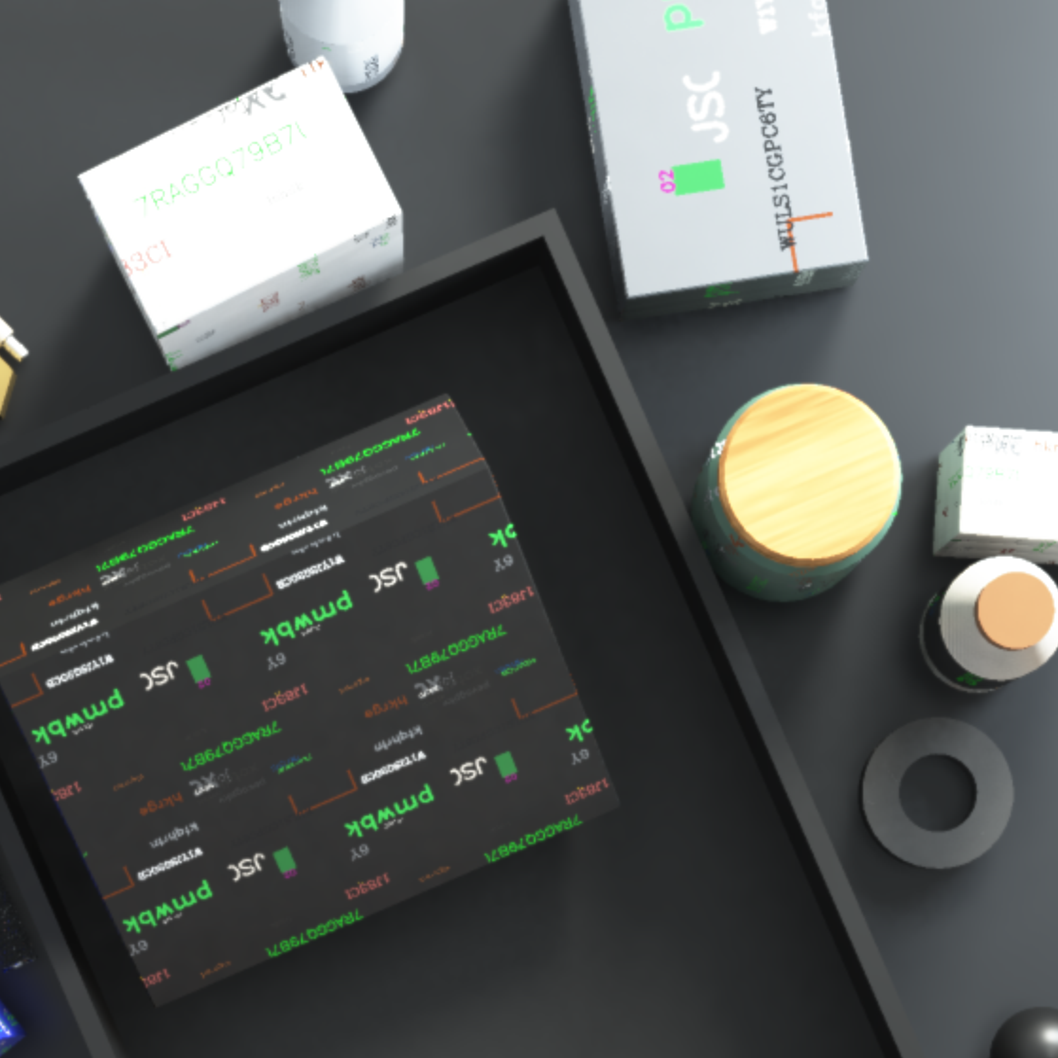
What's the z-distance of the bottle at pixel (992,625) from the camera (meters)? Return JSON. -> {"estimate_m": 1.67}
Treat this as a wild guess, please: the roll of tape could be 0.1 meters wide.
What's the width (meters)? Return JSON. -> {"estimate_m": 0.06}
